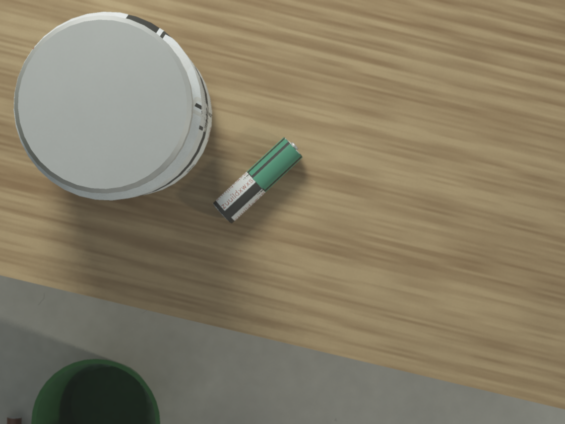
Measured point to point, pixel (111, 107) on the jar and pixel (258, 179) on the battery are 14 cm apart.
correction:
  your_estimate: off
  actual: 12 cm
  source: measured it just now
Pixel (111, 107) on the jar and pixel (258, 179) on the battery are 12 cm apart.
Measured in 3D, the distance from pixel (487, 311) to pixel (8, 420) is 37.4 cm.
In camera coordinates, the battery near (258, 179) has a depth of 64.9 cm.
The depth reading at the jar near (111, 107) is 54.3 cm.
